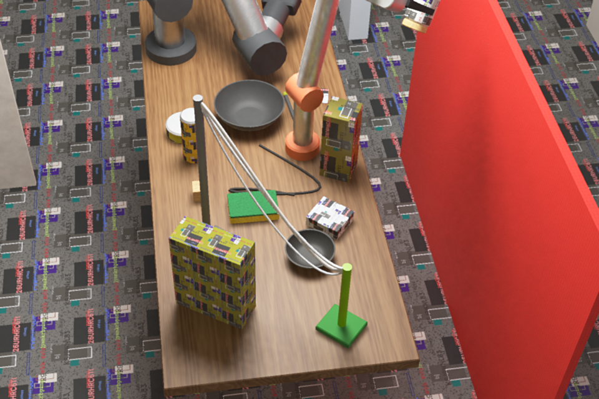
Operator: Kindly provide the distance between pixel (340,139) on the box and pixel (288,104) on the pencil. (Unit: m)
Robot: 0.3 metres
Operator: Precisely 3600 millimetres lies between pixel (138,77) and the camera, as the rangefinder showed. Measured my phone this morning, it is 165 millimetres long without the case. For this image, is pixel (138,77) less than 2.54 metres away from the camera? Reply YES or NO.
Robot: NO
